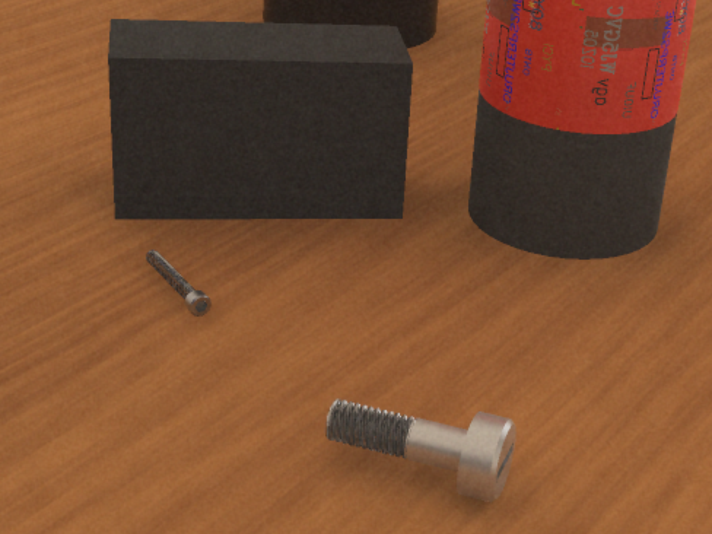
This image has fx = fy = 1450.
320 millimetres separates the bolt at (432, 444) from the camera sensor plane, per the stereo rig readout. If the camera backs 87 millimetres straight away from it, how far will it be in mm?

Going by the figure you gave, it's 407 millimetres.

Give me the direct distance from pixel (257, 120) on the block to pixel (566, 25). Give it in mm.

94 millimetres

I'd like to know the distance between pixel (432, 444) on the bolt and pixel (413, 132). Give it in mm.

I get 211 millimetres.

